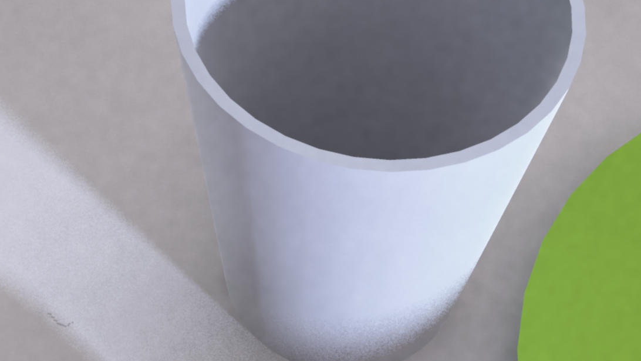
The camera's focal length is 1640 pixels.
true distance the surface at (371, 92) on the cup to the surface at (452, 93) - 2.5 centimeters.
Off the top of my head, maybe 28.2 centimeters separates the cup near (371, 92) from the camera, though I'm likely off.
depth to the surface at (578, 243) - 43.9 centimeters.
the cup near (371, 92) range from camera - 43.5 centimeters.
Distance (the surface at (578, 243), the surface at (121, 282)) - 12.3 centimeters.
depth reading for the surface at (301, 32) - 41.6 centimeters.
